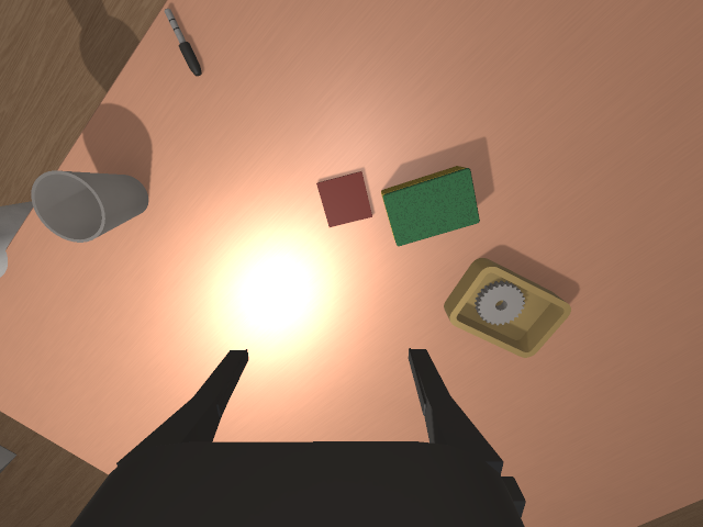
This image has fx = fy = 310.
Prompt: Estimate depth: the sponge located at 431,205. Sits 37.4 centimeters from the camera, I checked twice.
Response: 37.4 centimeters

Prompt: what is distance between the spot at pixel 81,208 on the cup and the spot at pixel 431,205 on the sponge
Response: 44 centimeters

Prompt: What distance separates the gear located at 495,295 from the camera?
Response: 44.8 centimeters

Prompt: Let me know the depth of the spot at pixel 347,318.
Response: 49 centimeters

